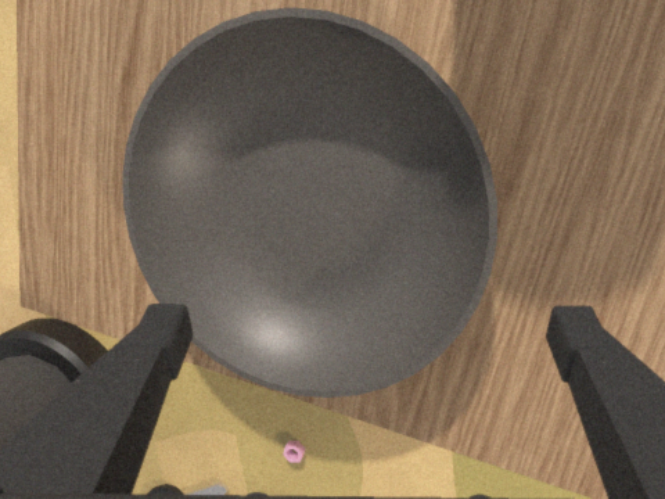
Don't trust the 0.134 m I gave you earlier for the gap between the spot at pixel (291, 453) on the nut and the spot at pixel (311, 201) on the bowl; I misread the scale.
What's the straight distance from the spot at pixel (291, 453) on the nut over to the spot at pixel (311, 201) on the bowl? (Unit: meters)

They're about 0.137 m apart.

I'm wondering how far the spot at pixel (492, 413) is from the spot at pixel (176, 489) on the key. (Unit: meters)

Straight line: 0.19 m.

